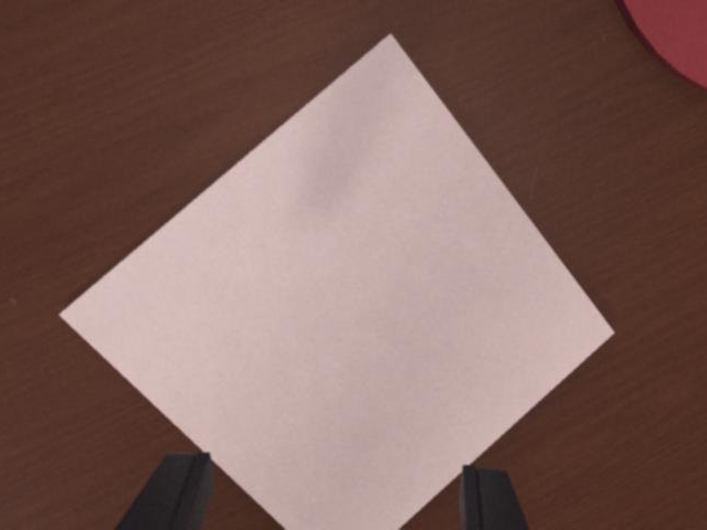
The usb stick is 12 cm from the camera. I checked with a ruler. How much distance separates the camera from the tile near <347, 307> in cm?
17.9 cm.

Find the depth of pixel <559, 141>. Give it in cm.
18.5 cm.

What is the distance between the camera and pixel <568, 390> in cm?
19.8 cm.

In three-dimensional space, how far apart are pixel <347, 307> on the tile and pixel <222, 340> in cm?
3.1 cm.

